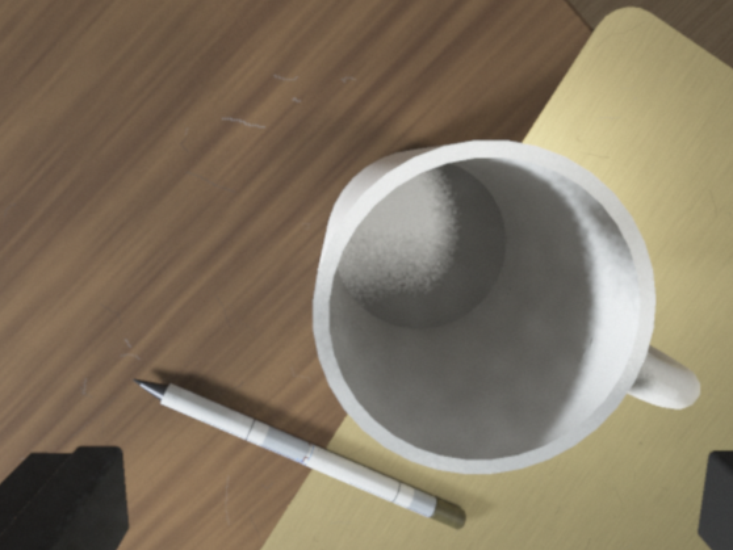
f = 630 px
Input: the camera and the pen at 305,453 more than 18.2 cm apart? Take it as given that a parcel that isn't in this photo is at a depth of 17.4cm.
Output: Yes
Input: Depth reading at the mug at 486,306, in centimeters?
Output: 21.7
